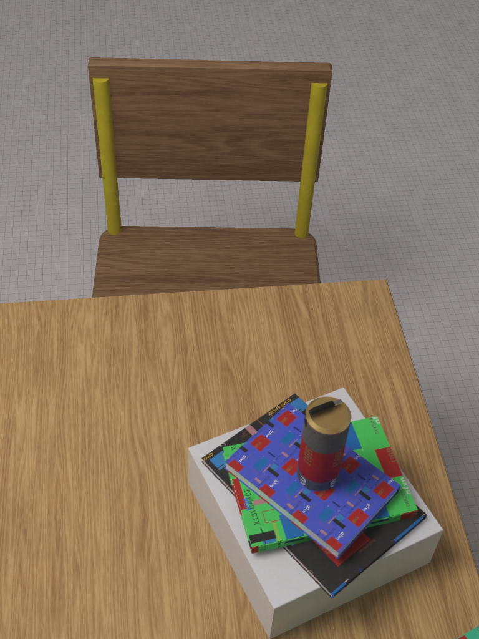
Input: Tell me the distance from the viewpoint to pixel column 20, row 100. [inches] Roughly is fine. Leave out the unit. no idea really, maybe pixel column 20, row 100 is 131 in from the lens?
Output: 114
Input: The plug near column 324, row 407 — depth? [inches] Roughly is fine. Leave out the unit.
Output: 41
